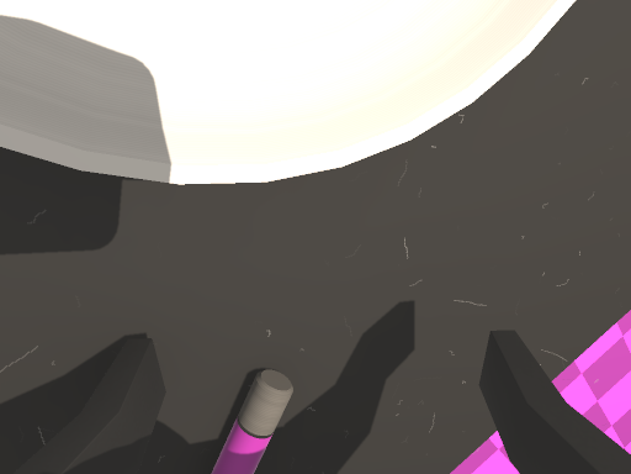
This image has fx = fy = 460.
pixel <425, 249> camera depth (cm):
13.1
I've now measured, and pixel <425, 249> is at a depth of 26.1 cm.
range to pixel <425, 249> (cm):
26.1
